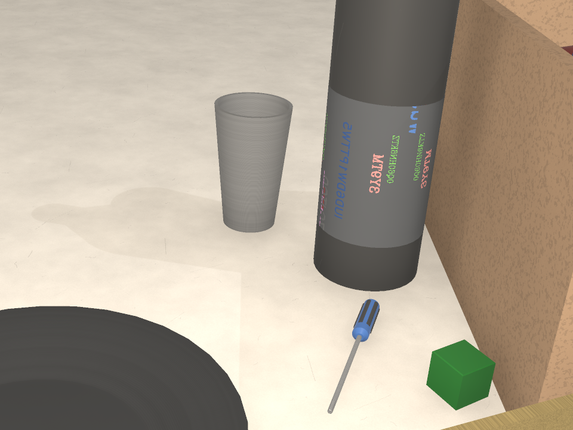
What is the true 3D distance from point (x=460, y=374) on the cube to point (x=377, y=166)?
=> They're about 0.165 m apart.
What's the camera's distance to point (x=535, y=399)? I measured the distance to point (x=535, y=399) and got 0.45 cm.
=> Roughly 0.45 m. The 0.45 cm figure must have the wrong number or unit.
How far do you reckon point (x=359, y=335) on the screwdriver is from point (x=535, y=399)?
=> Just about 0.137 m.
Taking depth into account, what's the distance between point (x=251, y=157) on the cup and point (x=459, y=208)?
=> 0.177 m
